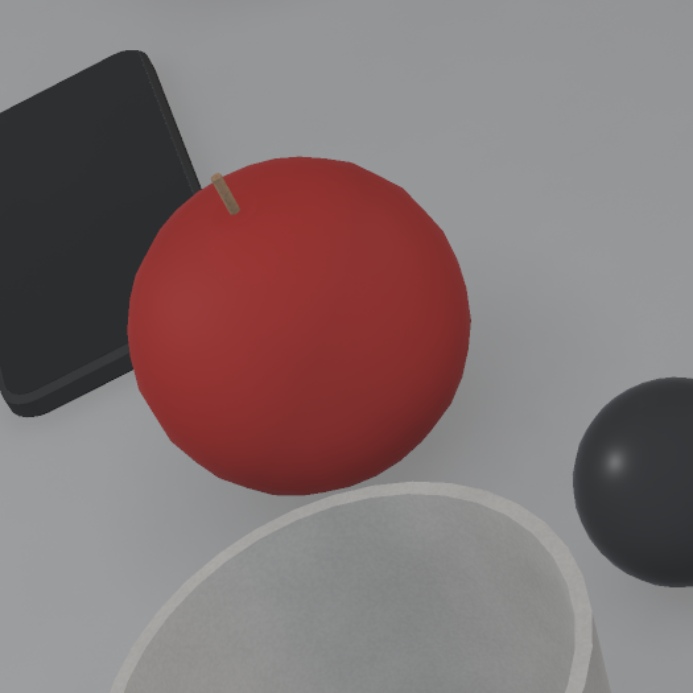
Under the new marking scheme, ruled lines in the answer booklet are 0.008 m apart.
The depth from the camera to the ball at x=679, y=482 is 0.488 m.
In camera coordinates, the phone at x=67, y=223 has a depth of 0.692 m.
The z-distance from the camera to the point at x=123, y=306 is 0.653 m.
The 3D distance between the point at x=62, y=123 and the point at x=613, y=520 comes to 0.29 m.
